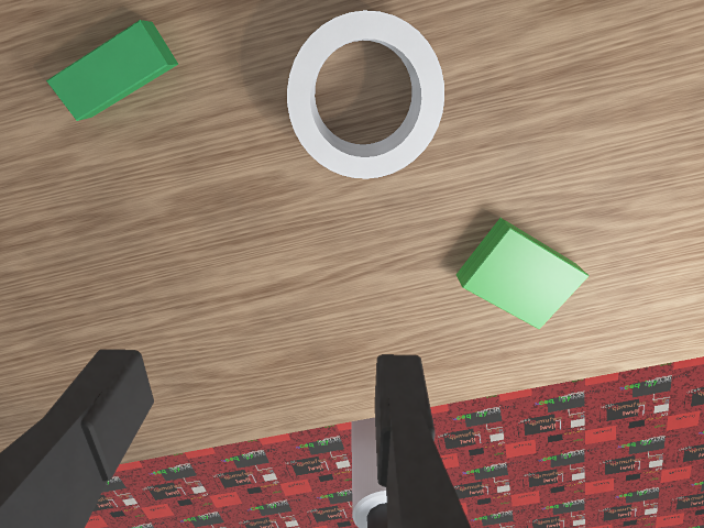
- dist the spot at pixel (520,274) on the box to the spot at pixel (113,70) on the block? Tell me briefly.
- roughly 35.7 cm
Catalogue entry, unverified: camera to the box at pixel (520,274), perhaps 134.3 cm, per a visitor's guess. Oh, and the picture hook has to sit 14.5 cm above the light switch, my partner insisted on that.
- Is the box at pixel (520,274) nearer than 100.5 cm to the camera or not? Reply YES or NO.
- YES
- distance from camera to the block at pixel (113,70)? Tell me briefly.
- About 30.8 cm.
